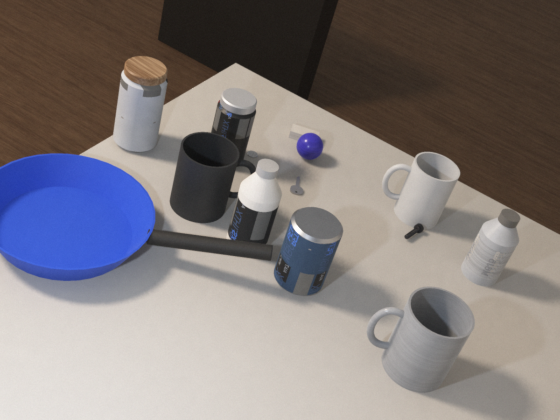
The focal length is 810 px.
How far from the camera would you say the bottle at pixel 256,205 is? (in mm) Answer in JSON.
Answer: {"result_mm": 1118}
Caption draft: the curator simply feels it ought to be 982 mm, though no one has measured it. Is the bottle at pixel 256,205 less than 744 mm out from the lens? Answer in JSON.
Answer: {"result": false}
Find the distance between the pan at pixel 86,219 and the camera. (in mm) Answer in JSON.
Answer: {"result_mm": 1151}
